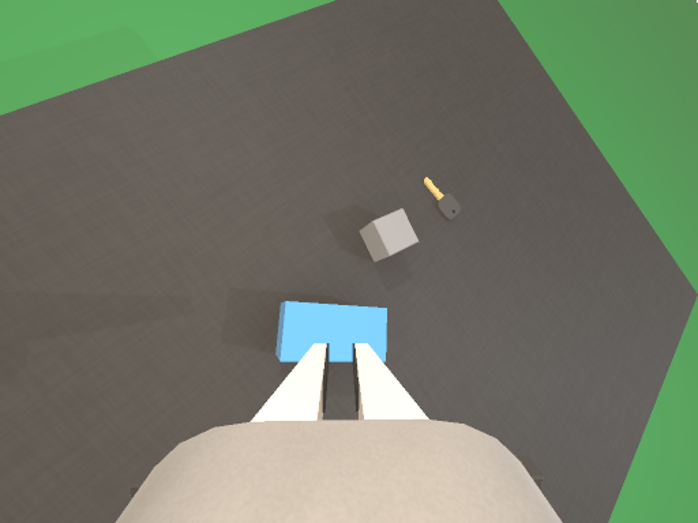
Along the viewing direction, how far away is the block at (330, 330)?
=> 177 millimeters
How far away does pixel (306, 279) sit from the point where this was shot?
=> 209 millimeters
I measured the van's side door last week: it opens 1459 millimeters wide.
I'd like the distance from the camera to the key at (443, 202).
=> 261 millimeters
